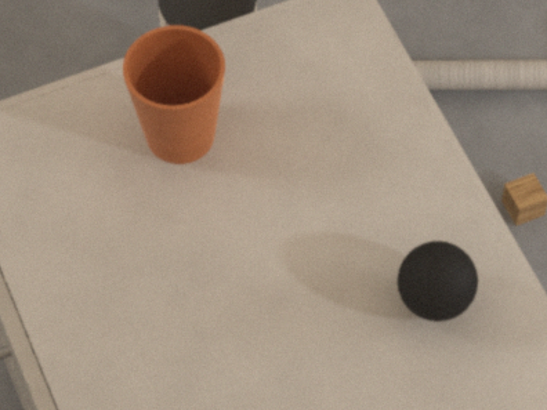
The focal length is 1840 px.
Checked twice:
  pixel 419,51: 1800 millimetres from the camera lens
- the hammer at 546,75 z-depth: 1752 millimetres
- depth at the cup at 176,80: 1430 millimetres
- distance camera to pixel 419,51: 1800 millimetres
